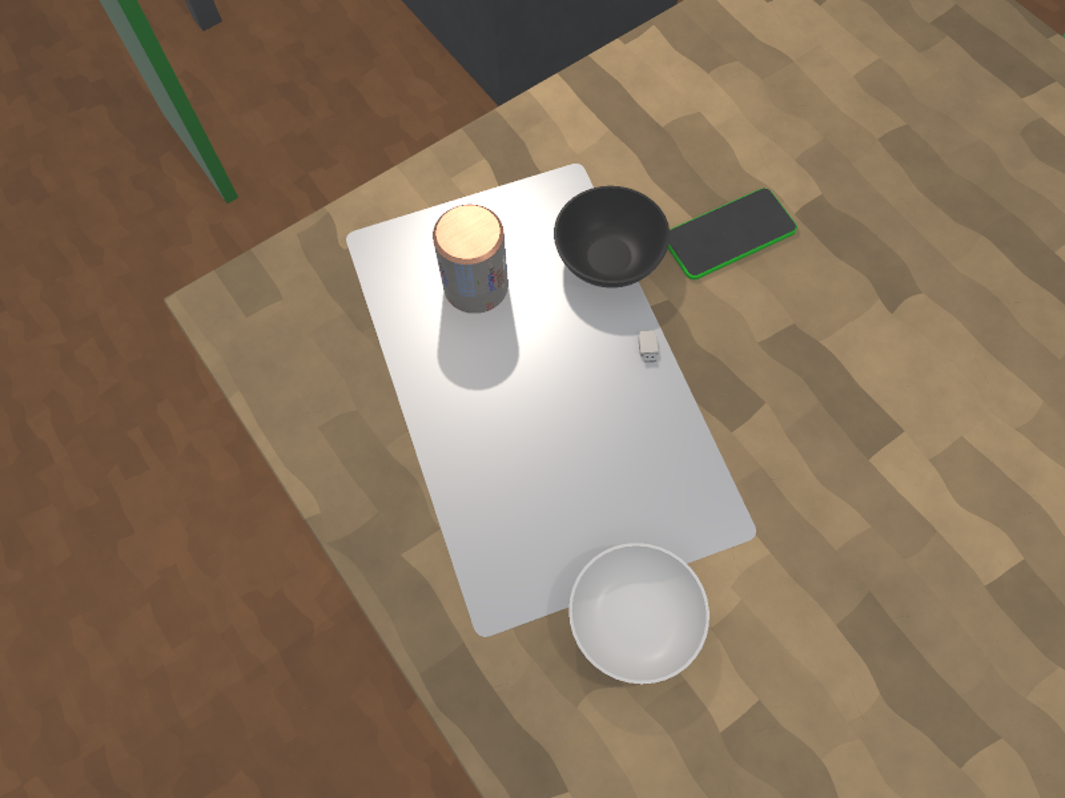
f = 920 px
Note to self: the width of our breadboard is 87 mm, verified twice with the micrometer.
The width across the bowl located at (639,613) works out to 130 mm.
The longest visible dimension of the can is 123 mm.
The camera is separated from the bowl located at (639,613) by 894 mm.
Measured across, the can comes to 69 mm.
